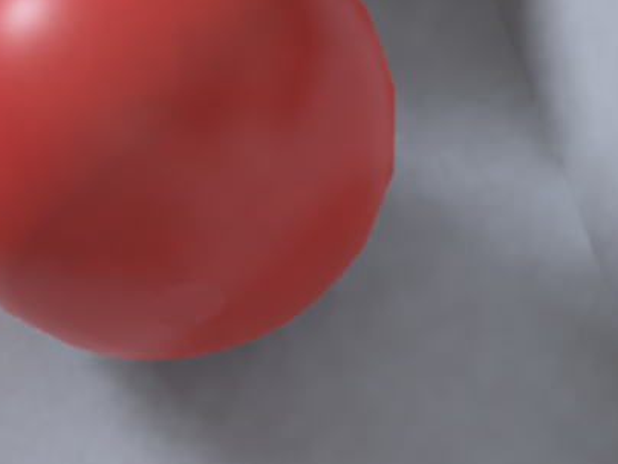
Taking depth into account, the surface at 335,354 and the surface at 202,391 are 2.4 cm apart.
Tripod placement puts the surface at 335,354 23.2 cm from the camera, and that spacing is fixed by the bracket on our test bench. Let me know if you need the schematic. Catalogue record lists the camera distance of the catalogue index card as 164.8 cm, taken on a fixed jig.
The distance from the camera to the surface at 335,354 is 23.2 cm.
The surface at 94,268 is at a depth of 18.6 cm.
